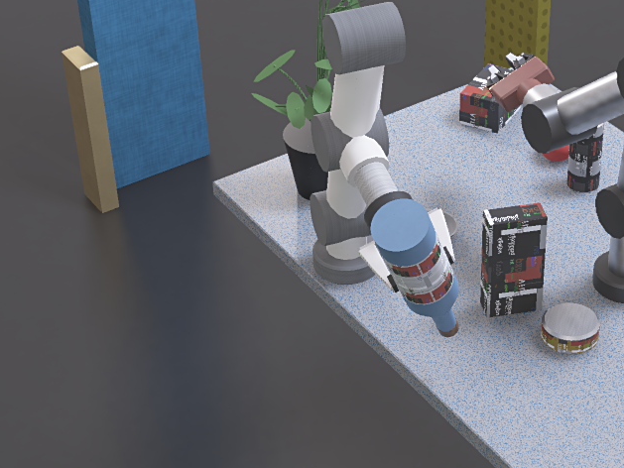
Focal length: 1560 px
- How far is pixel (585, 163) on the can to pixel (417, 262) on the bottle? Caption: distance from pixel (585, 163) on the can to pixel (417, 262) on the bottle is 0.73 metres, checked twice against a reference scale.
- 0.73 metres.
